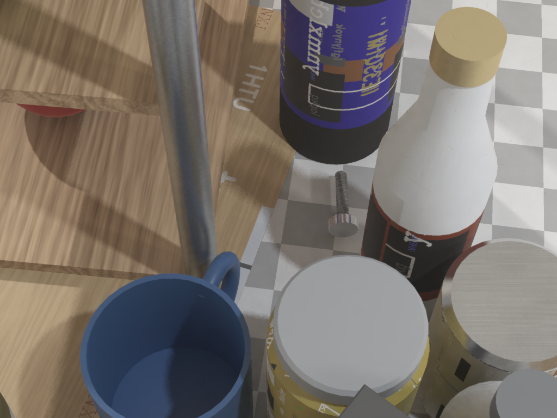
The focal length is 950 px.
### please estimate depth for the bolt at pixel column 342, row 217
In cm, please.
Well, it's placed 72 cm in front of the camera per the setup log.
72 cm

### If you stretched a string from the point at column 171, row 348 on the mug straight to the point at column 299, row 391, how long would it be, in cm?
18.4 cm

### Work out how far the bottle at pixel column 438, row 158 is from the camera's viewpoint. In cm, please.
53.2 cm

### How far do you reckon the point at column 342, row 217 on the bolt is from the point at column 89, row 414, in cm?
23.2 cm

